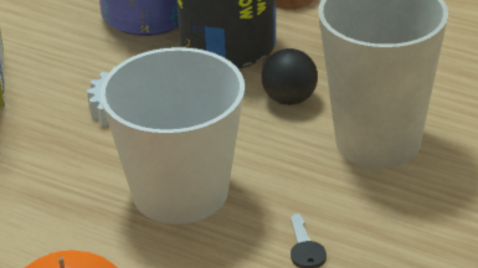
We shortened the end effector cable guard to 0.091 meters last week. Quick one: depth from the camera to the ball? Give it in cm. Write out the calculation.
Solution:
True size ~ 3.8 cm
Edges: (261, 76), (317, 76)
Size in pixels = 317 - 261 = 56 px
Focal length ~ 1280 px
Distance = focal length * true size / size in pixels = 1280 * 3.8 / 56 = 86.9 cm
